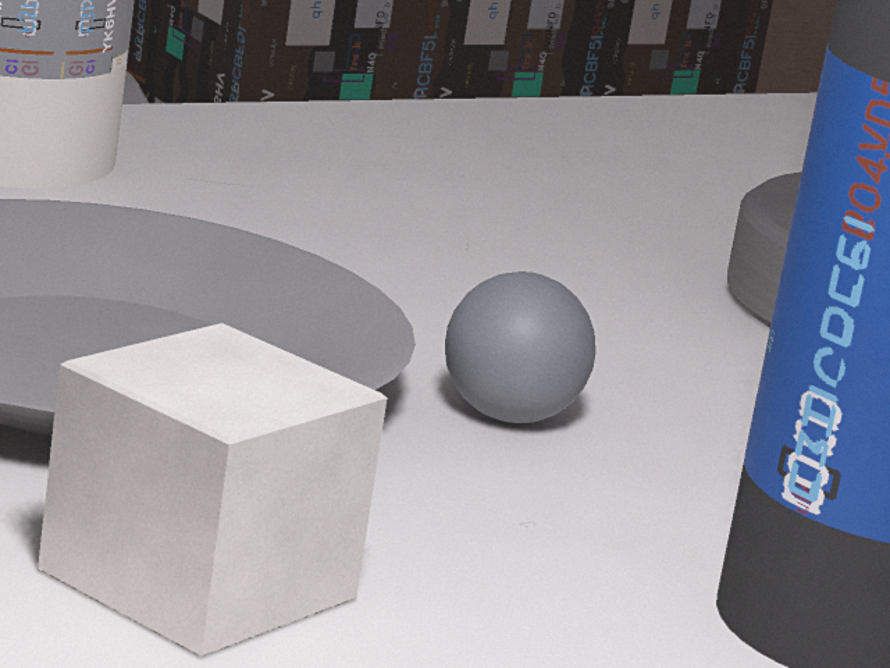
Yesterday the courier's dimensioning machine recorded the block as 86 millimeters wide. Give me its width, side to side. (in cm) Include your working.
Actual size = 8.6 cm, as given
There's nothing to calculate: the width is 8.6 cm.
